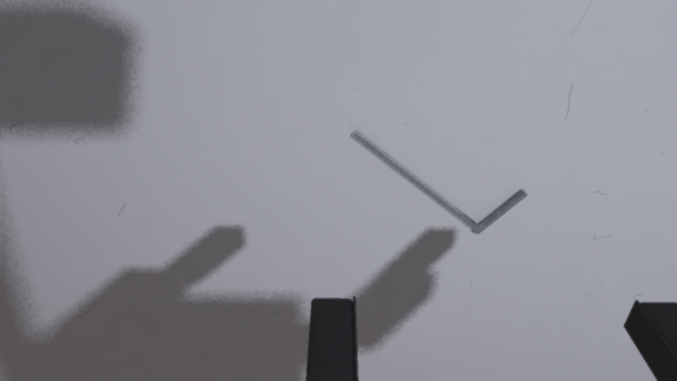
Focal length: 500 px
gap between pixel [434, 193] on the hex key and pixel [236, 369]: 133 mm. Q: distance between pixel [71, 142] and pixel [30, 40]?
35 mm
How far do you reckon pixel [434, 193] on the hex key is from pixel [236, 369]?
133 mm
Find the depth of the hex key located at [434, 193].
182 mm
